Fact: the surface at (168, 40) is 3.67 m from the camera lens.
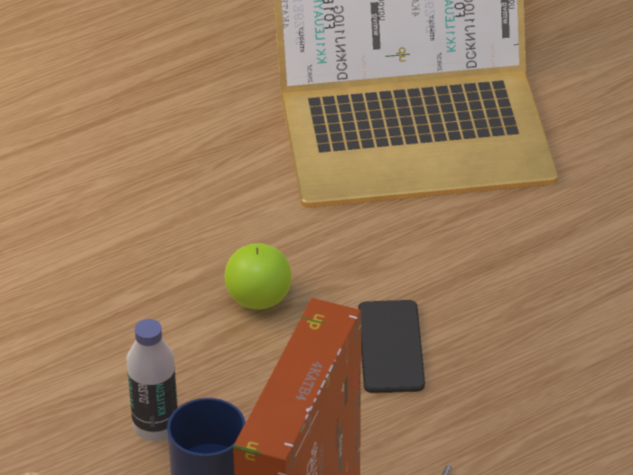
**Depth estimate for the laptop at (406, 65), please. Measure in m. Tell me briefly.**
Depth: 3.56 m.

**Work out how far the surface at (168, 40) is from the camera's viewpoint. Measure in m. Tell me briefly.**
3.67 m, as you mentioned.

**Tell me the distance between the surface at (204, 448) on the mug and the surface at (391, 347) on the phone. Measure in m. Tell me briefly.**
Straight line: 0.3 m.

